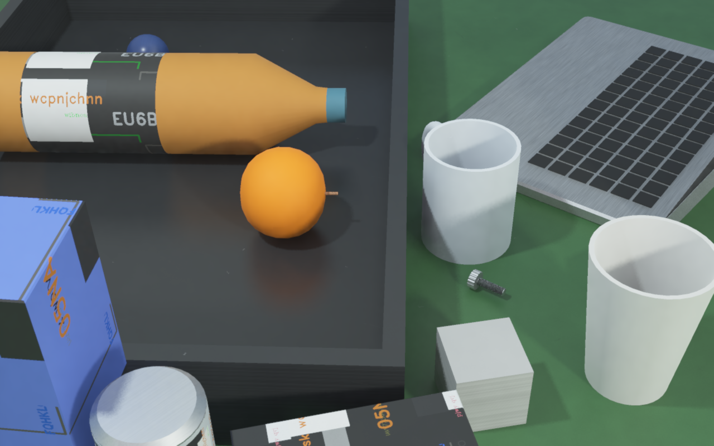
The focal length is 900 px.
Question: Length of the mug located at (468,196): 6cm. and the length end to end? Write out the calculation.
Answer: True span = 6.0 cm (as stated)
There's nothing to calculate: the length is 6.0 cm.
